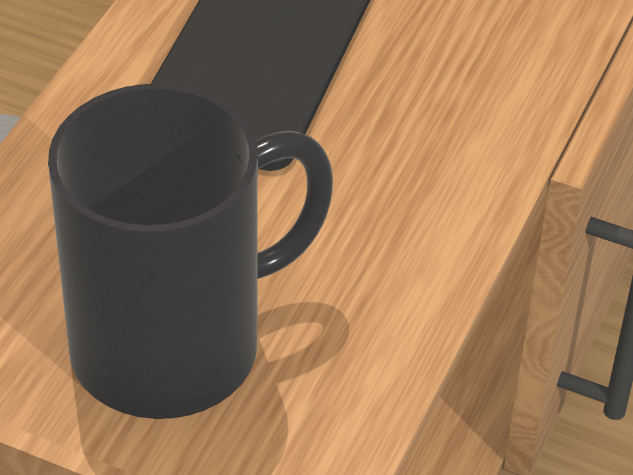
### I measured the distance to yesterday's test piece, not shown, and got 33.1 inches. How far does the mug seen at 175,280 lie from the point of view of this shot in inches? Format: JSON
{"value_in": 26.6}

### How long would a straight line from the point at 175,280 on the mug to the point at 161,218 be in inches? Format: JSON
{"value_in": 3.2}

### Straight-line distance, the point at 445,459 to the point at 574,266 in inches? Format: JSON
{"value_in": 5.9}

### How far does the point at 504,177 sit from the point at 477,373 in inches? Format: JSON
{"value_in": 8.4}

